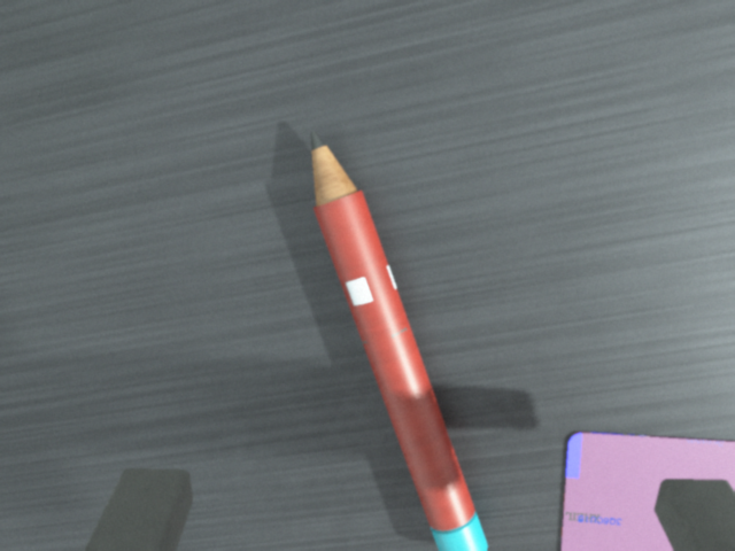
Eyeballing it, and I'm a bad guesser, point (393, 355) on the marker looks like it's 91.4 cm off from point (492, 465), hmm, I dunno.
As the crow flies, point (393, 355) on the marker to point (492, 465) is 4 cm.
